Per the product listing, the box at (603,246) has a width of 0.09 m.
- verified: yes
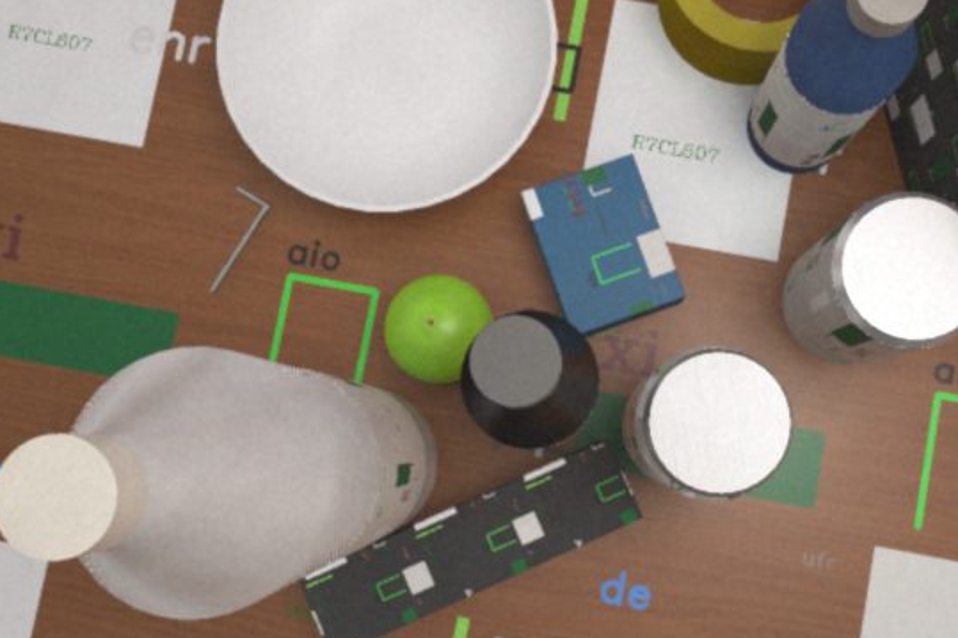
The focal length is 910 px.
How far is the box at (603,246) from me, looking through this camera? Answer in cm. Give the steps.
Real span = 9.0 cm, as given
Edges: (546, 267), (658, 227)
Apparent span = sqrt((658 - 546)^2 + (267 - 227)^2) = 119 px
Depth = focal length * real span / apparent span = 910 * 9.0 / 119 = 68.8 cm
